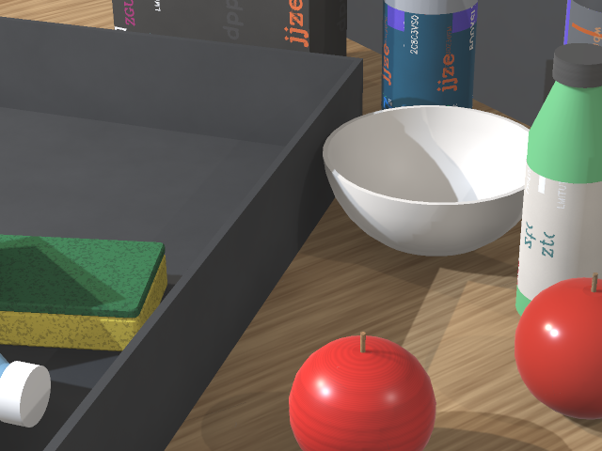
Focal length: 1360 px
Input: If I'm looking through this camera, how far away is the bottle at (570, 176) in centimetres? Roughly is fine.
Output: 72 cm
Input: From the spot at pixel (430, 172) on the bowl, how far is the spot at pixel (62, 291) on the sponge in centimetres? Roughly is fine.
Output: 27 cm
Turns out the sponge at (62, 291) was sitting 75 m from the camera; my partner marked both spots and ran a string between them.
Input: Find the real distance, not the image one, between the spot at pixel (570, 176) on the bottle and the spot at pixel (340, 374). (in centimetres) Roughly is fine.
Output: 18 cm
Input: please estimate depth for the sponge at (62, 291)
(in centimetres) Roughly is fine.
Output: It looks closer to 75 cm, so I'd double-check that 75 m.
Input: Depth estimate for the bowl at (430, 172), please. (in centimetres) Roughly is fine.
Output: 90 cm
